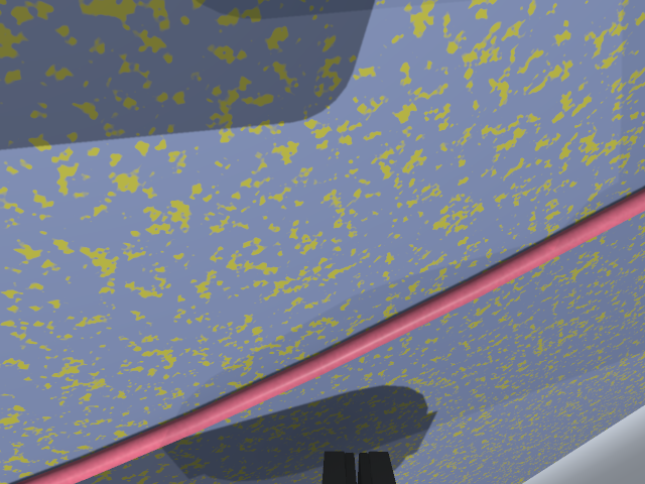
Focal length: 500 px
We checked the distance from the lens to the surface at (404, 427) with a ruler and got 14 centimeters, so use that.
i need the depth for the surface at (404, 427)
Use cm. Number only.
14
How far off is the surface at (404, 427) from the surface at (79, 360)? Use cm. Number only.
9.6
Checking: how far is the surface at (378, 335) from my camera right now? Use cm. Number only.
9.4
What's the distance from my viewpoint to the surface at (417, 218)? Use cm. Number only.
7.9
